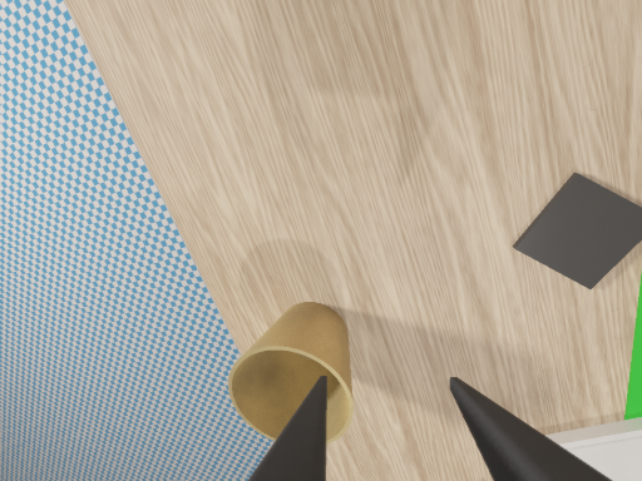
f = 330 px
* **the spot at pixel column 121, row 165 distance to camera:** 46 in
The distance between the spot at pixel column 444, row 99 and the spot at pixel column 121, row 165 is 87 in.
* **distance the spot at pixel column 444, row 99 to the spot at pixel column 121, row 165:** 87 in
